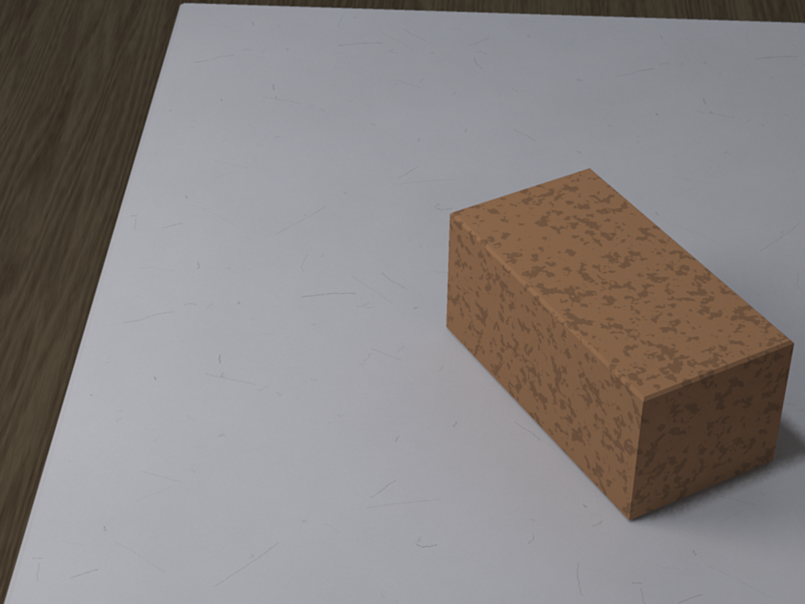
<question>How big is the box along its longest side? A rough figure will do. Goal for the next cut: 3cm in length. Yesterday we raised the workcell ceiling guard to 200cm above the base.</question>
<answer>Approximately 11cm.</answer>
